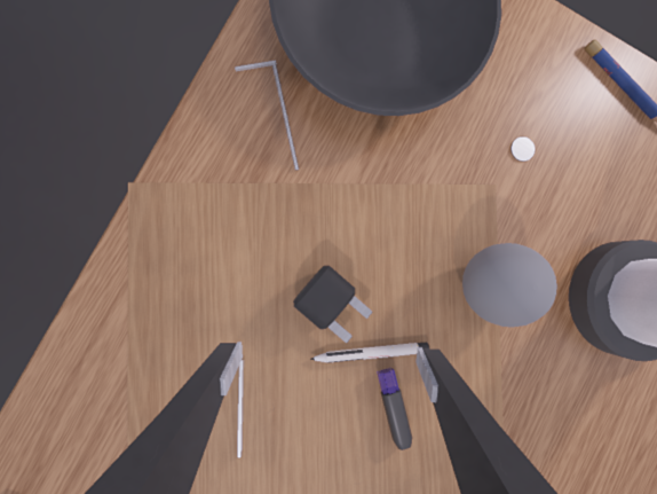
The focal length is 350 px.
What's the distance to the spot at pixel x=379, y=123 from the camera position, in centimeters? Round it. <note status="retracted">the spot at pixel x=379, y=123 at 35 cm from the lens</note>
27 cm.

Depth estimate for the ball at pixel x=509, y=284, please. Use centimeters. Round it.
22 cm.

